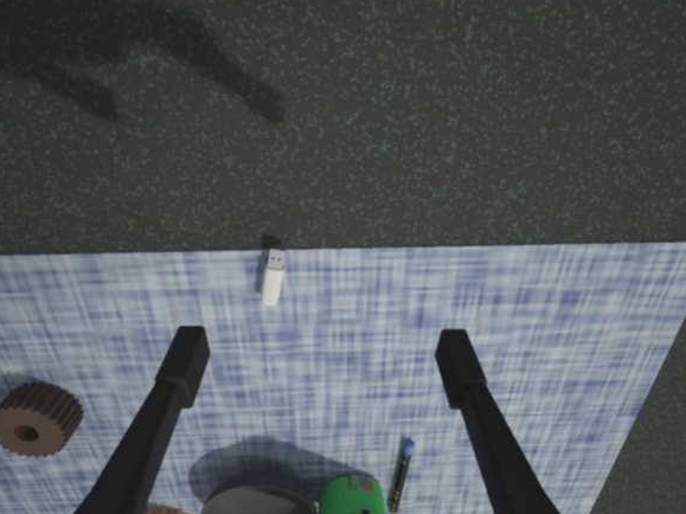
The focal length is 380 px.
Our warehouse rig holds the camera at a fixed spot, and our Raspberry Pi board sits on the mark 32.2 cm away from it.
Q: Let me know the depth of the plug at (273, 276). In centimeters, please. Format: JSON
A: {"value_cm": 21.2}
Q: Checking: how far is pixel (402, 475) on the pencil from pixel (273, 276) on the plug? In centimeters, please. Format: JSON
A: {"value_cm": 20.5}
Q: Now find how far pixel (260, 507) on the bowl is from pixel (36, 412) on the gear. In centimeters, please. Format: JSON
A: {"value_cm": 18.5}
